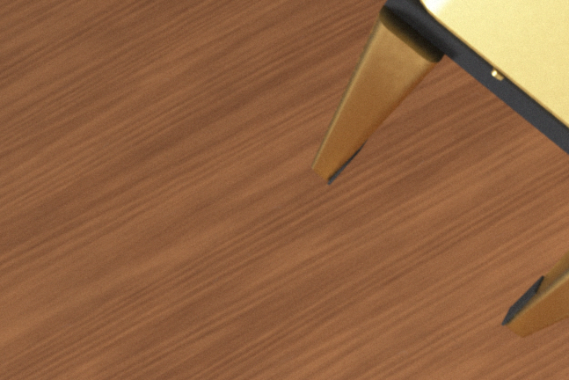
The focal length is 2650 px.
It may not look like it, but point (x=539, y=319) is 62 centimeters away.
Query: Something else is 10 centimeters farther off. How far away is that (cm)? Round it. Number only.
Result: 72
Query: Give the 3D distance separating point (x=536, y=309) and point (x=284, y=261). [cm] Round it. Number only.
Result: 111
